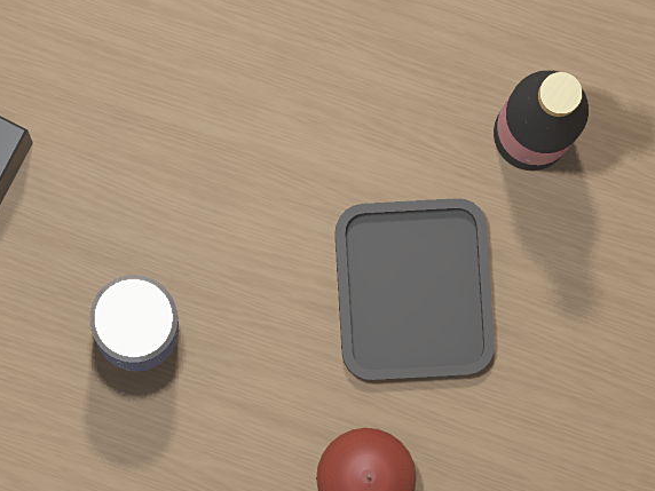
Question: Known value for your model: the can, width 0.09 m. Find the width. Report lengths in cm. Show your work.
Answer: Real span = 9.0 cm, as given
No estimate is needed, so the answer is 9.0 cm.
